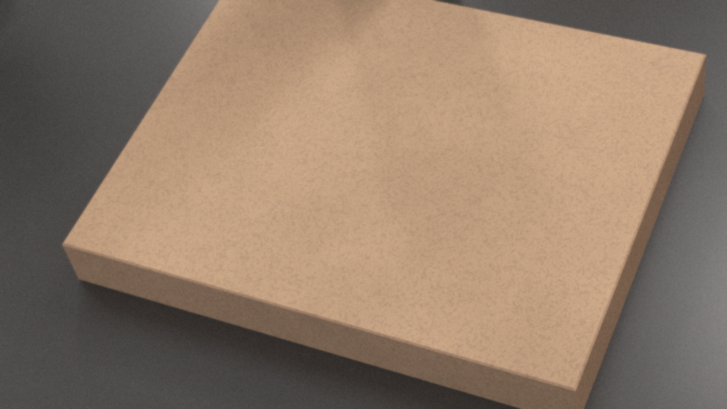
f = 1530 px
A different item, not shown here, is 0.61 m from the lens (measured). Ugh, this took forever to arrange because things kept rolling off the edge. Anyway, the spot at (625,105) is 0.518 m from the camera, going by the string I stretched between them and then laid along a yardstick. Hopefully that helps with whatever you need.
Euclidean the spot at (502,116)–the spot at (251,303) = 0.109 m
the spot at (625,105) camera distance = 0.518 m
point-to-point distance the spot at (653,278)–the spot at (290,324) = 0.119 m
